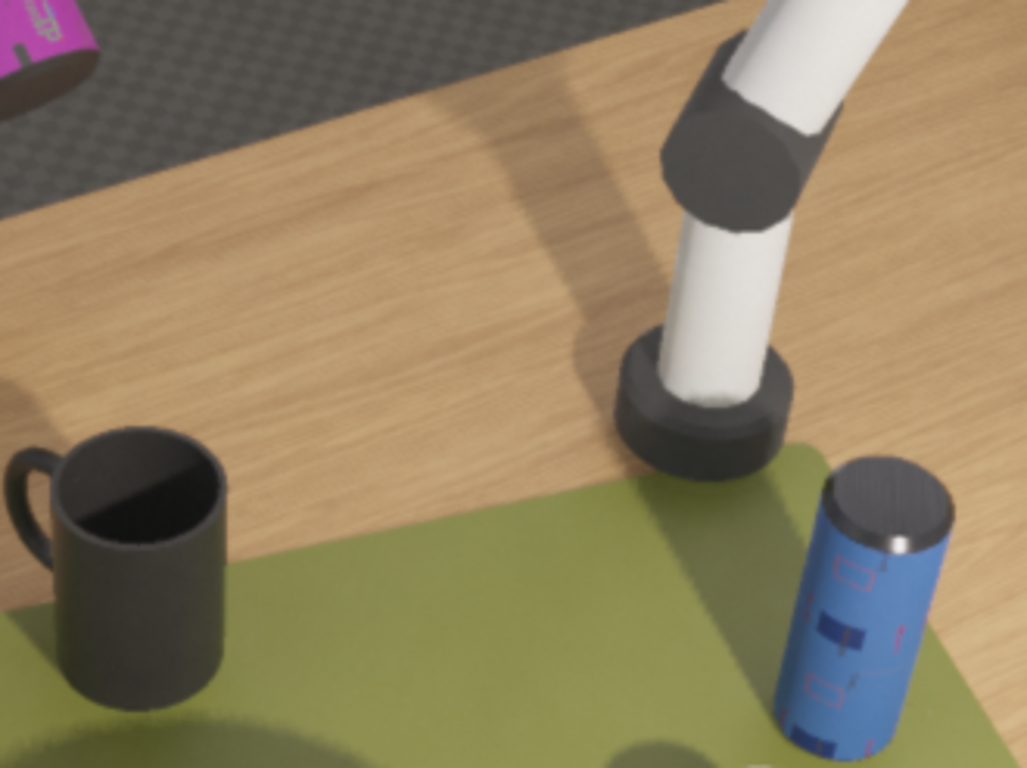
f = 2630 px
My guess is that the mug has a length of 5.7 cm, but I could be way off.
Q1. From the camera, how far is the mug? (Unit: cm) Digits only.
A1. 101.9

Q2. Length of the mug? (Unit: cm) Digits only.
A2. 11.2

